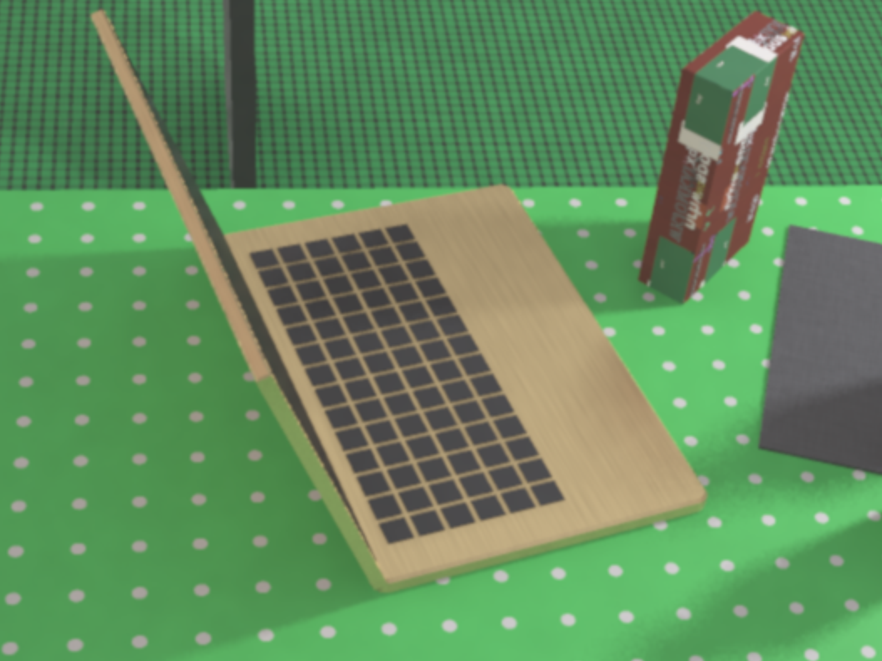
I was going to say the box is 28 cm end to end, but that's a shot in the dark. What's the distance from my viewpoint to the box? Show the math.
True size ≈ 19.1 cm
Opposite edges: (676, 300), (753, 12)
Size in the image = √((753 - 676)² + (300 - 12)²) = 298 px
Focal length ≈ 1700 px
Depth = focal length · true size / size in the image = 1700 · 19.1 / 298 = 109.0 cm
